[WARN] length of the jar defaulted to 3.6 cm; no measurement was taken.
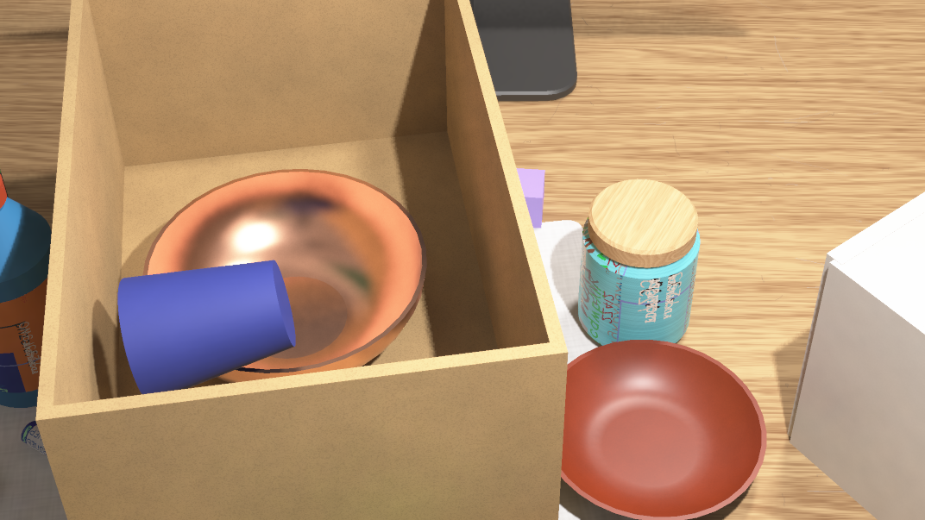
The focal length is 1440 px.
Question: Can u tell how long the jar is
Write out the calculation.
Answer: Distance from the camera ≈ 91.6 cm
Endpoints: (634, 339), (645, 179)
Span in pixels = sqrt((645 - 634)^2 + (339 - 179)^2) = 160 px
Actual span = distance from the camera * span in pixels / focal length = 91.6 * 160 / 1440 = 10.2 cm
